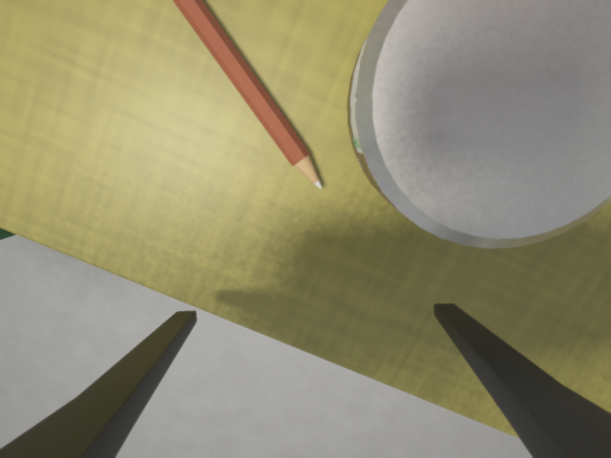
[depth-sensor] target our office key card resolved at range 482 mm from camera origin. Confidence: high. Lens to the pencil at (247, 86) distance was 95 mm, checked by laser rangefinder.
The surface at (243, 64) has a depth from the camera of 95 mm.
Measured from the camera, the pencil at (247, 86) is 95 mm away.
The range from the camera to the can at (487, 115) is 77 mm.
